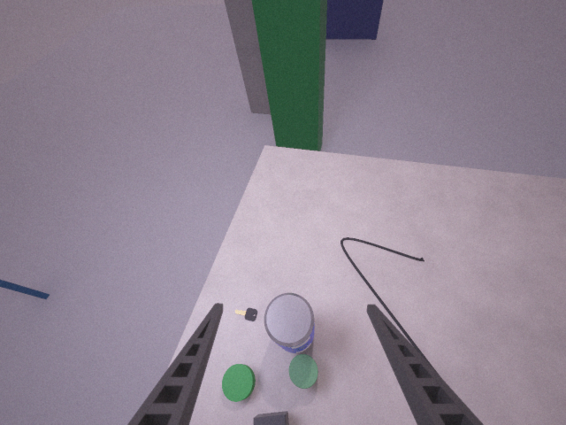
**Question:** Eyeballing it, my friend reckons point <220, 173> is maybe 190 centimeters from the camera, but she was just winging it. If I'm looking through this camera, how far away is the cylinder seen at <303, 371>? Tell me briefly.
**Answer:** The distance from the camera to the cylinder seen at <303, 371> is 36 centimeters.

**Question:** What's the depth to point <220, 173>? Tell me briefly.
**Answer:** The distance between the lens and point <220, 173> is 195 centimeters.

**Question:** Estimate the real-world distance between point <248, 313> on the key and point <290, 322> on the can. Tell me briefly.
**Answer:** Going straight from point <248, 313> on the key to point <290, 322> on the can covers 15 centimeters.

